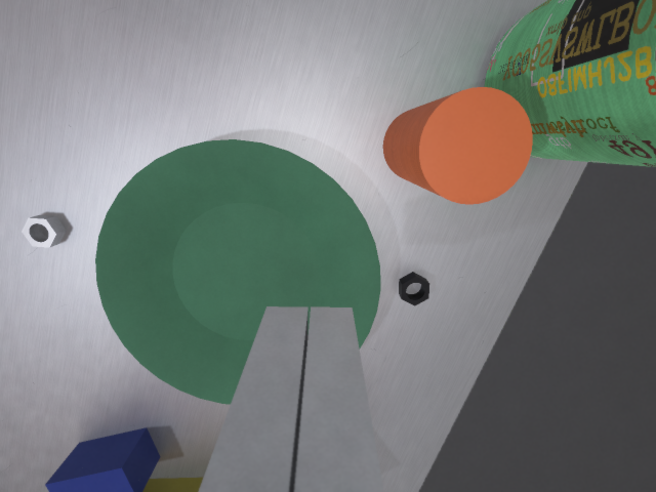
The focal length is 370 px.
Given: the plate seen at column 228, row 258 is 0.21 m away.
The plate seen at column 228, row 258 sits 0.21 m from the camera.
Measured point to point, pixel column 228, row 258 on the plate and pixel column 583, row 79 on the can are 0.177 m apart.
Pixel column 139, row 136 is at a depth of 0.195 m.
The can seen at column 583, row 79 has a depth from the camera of 0.117 m.
